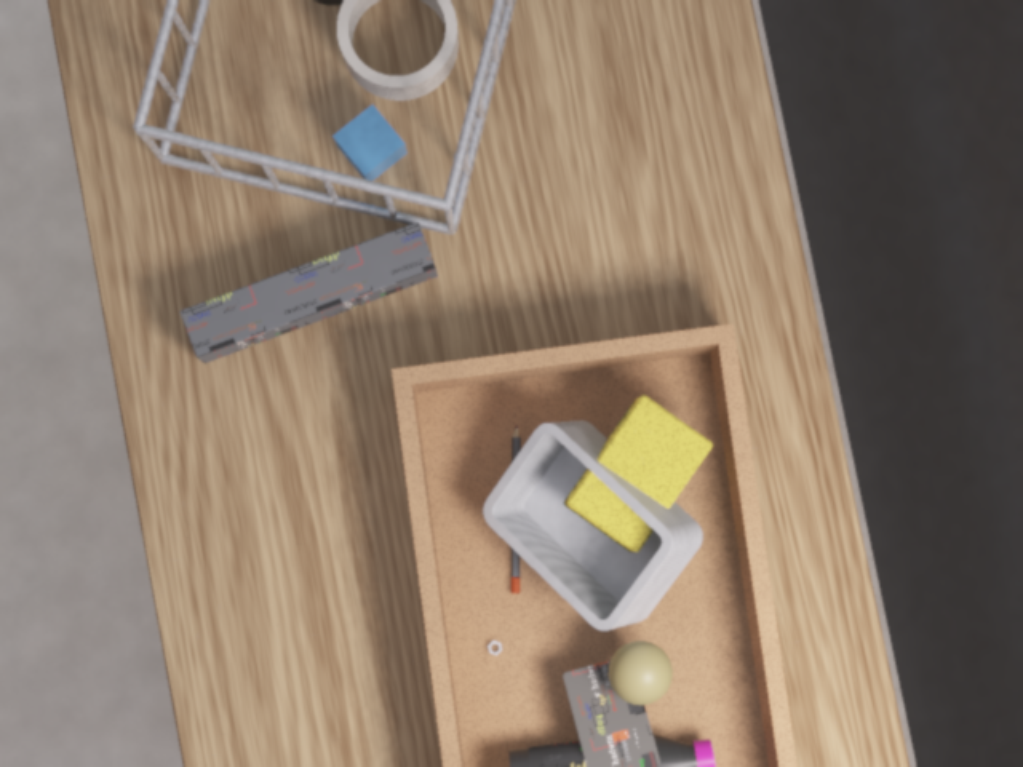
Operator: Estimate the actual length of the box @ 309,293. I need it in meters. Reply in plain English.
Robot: The longest visible dimension of the box @ 309,293 is 0.19 m.
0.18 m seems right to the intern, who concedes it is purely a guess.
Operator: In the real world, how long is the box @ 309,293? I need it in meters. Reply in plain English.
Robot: The span of the box @ 309,293 along its longest direction is 0.19 m.
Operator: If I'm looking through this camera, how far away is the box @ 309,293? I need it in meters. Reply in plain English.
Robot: Seen from the camera, the box @ 309,293 lies at a depth of 1.74 m.
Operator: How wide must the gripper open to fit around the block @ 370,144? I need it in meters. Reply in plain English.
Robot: Edge to edge, the block @ 370,144 spans 0.04 m.
